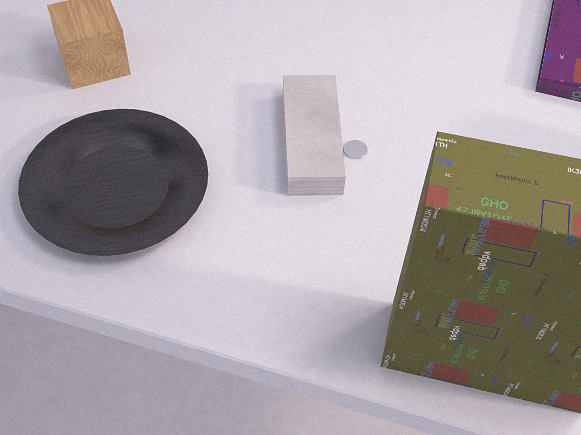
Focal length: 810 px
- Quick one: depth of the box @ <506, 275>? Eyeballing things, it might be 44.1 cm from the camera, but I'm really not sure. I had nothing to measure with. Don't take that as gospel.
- 49.6 cm
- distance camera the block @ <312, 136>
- 73.6 cm
